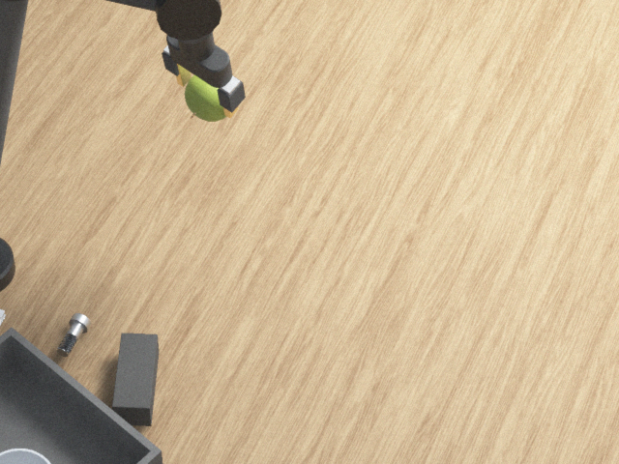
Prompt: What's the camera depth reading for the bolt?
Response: about 2.21 m

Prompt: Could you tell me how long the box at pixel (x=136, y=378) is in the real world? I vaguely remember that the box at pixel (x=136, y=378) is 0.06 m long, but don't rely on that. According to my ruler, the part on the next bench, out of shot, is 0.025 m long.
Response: about 0.13 m

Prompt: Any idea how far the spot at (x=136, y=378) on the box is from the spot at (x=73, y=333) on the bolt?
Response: about 0.14 m

